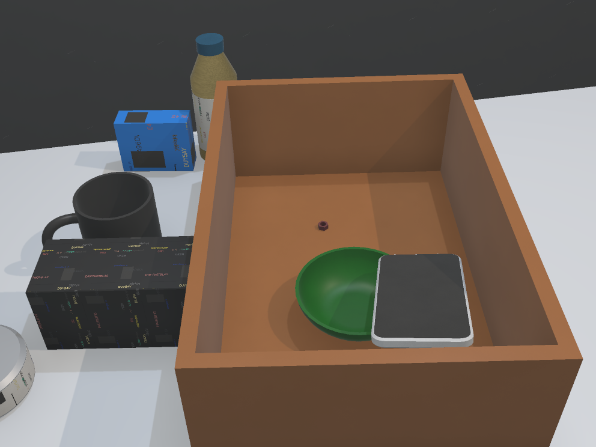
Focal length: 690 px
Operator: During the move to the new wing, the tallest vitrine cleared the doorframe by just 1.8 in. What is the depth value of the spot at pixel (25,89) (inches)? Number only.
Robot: 44.7
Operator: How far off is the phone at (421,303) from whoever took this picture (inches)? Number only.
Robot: 21.4
